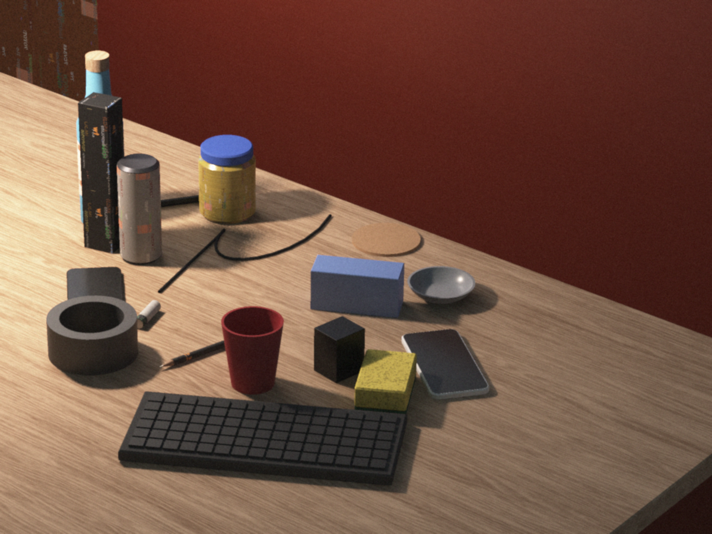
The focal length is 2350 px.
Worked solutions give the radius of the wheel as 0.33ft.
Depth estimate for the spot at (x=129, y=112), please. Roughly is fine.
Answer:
12ft.
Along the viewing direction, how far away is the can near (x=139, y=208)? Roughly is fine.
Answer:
10ft.
